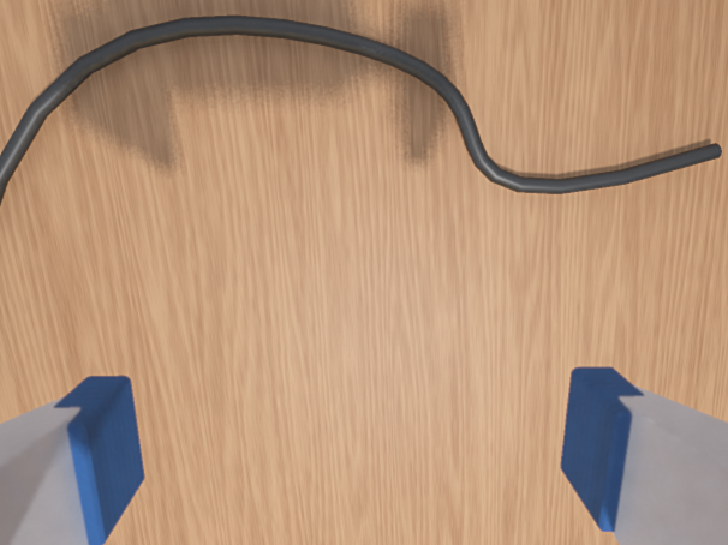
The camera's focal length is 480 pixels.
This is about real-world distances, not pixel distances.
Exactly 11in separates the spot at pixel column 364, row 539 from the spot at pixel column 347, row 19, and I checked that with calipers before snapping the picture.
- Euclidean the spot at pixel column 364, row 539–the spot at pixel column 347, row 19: 11in.
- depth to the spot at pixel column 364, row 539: 11in.
